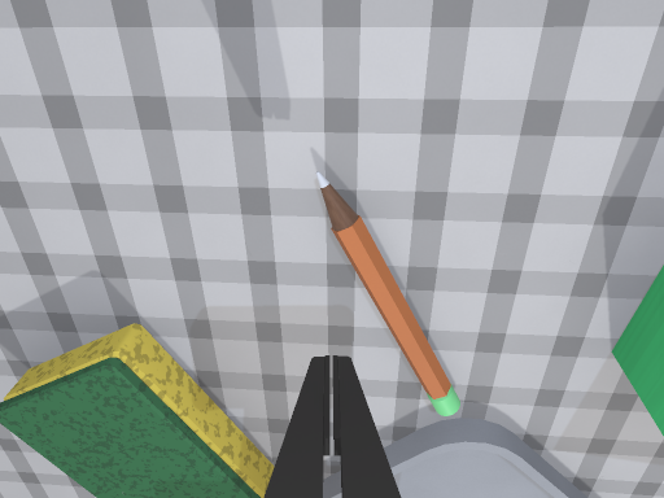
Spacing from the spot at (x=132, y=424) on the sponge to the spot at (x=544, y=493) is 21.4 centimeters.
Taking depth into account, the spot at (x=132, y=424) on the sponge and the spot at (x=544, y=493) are 21.4 centimeters apart.
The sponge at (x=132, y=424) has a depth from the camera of 20.3 centimeters.
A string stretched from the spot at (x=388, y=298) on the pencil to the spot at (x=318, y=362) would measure 5.6 centimeters.
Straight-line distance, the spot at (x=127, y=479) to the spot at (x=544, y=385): 20.5 centimeters.
